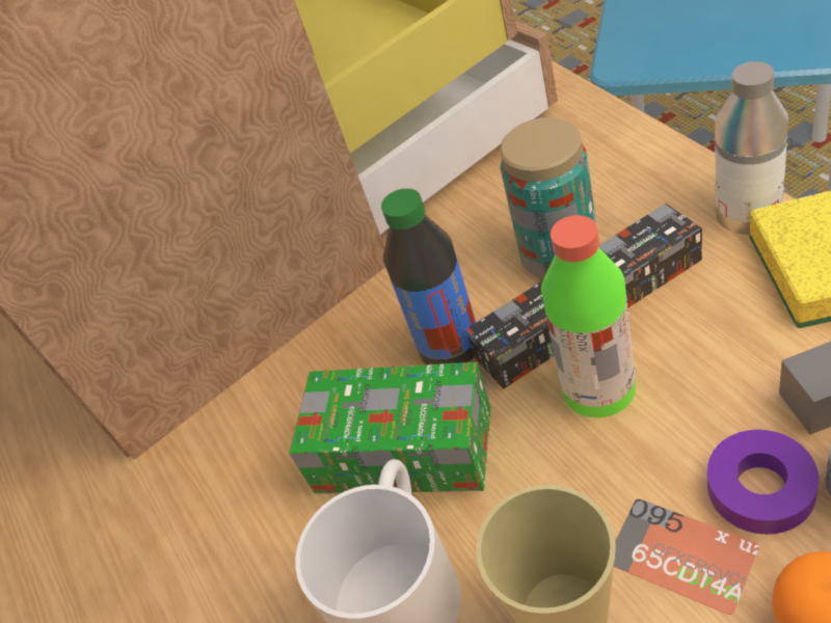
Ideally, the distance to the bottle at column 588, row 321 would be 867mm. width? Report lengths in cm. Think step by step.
Depth ≈ 62.6 cm
Endpoints: (548, 321), (627, 312)
Size in the image = √((627 − 548)² + (321 − 312)²) = 80 px
Focal length ≈ 910 px
Real size = depth × size in the image ÷ focal length = 62.6 × 80 ÷ 910 = 5.5 cm
